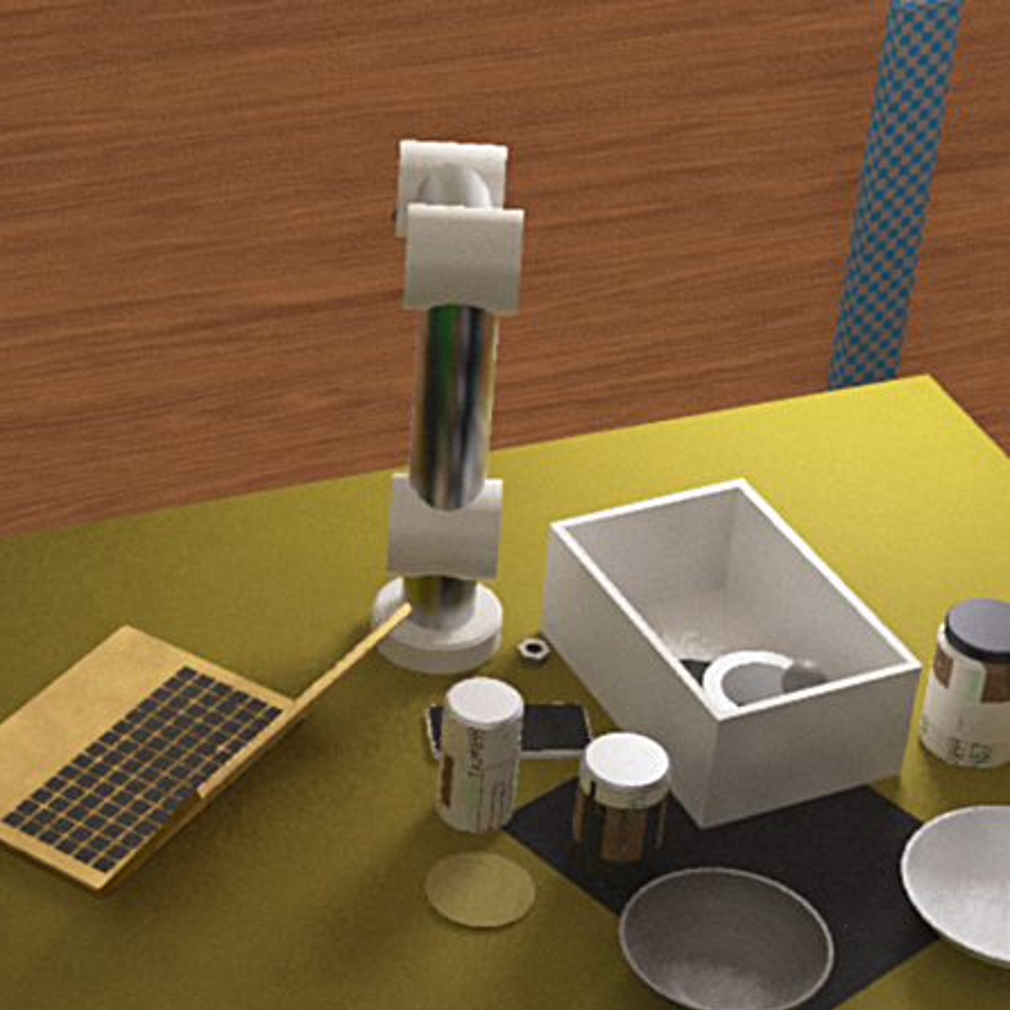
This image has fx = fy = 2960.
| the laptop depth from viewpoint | 2.56 m |
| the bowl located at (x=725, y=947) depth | 2.4 m |
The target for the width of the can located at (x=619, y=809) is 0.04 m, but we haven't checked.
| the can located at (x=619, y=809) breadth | 0.07 m |
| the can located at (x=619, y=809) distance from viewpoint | 2.41 m |
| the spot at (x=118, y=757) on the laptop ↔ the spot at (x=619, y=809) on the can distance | 0.44 m |
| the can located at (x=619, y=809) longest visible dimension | 0.13 m |
